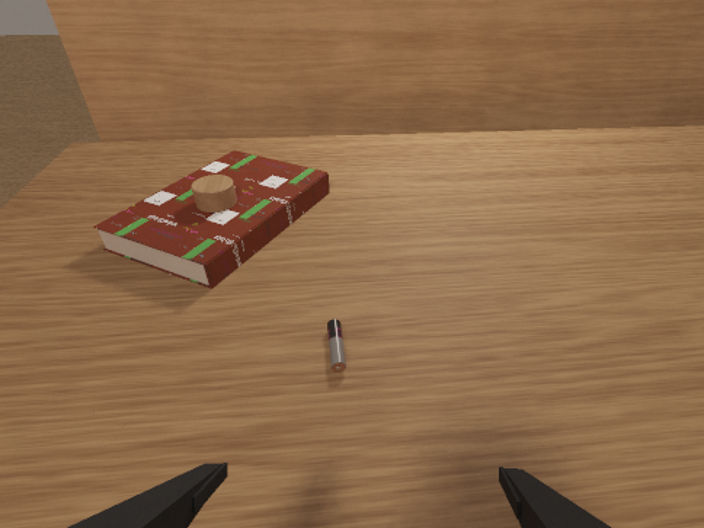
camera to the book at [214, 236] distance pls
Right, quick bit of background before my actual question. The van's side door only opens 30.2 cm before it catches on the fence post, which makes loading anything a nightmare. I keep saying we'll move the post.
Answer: 42.8 cm
